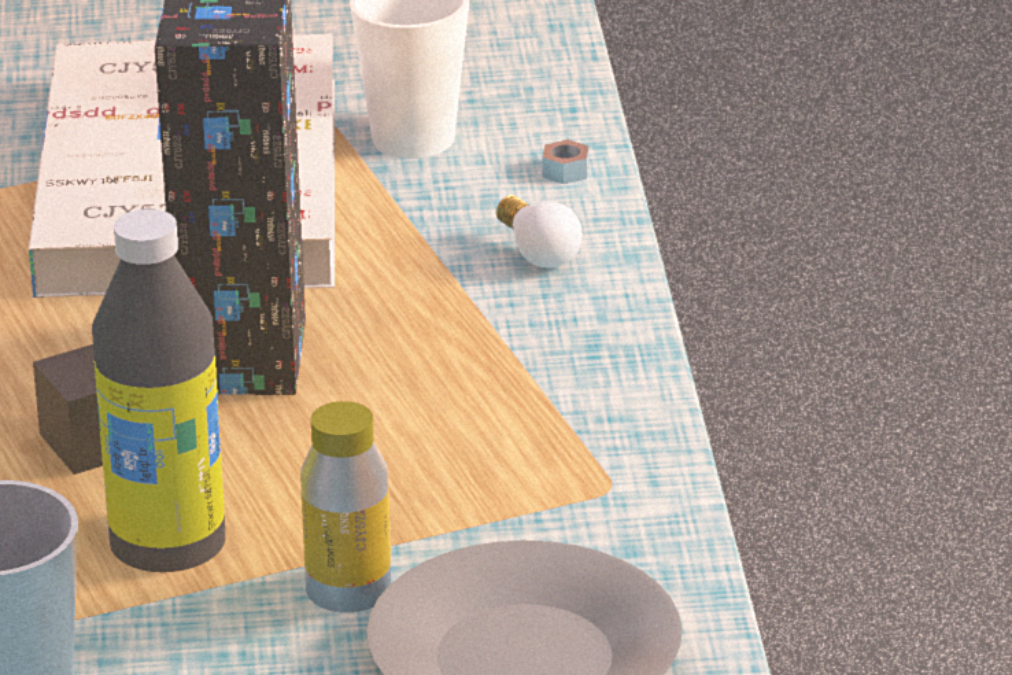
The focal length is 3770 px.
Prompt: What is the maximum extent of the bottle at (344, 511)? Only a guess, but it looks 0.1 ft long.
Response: 0.3 ft

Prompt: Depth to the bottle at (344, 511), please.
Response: 5.9 ft

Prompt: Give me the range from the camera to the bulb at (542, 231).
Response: 6.8 ft

